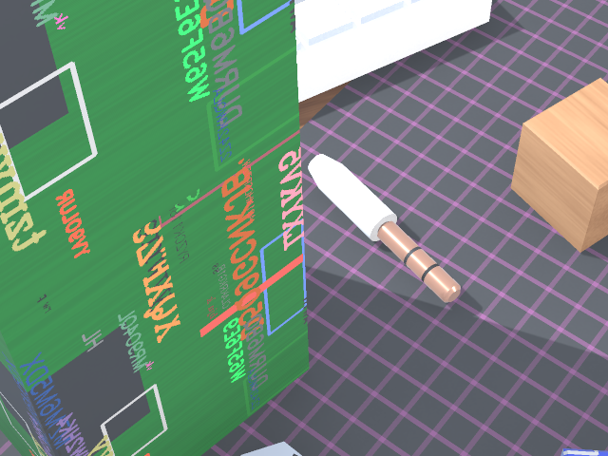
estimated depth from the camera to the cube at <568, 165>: 12.2in.
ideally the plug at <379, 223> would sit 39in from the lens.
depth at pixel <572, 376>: 12in.
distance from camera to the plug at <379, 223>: 12.8in.
